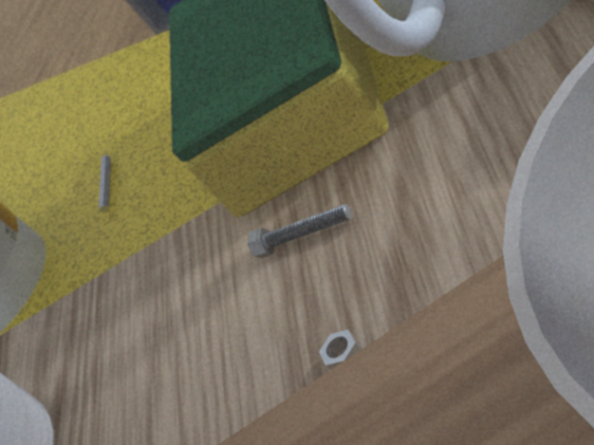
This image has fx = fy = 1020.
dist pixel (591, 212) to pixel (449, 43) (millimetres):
136
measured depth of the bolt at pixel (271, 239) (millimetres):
310
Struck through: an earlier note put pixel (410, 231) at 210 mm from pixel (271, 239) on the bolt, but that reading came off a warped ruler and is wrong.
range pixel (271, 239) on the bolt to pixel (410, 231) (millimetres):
47
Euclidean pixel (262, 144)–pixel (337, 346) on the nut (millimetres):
75
